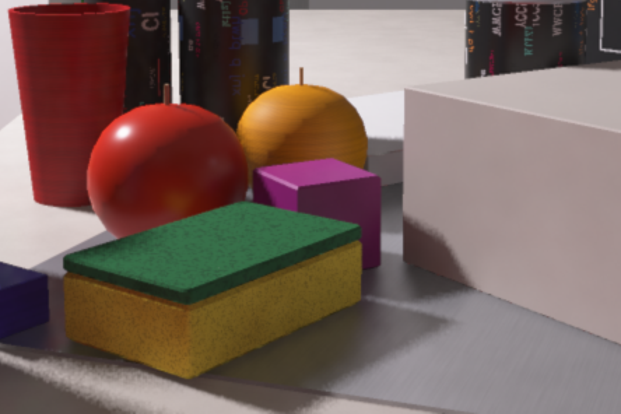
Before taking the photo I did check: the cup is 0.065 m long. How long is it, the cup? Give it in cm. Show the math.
Real span ~ 6.5 cm, as given
No estimate is needed, so the answer is 6.5 cm.
